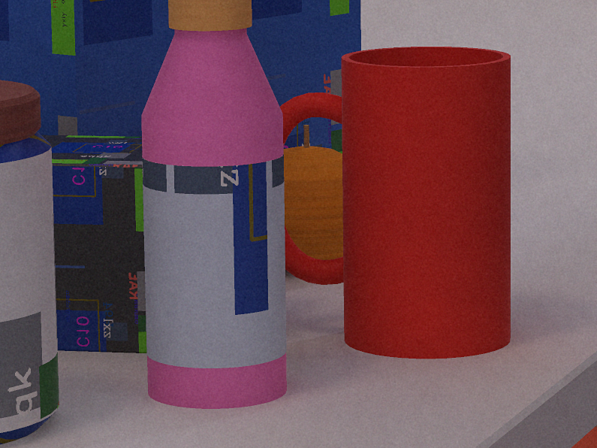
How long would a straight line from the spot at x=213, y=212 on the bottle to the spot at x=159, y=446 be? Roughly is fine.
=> 9 cm.
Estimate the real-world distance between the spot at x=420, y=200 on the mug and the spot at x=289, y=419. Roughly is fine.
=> 12 cm.
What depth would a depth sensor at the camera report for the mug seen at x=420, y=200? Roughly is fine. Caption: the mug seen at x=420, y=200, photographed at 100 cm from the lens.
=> 100 cm.
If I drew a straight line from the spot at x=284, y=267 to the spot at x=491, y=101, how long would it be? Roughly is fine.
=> 11 cm.
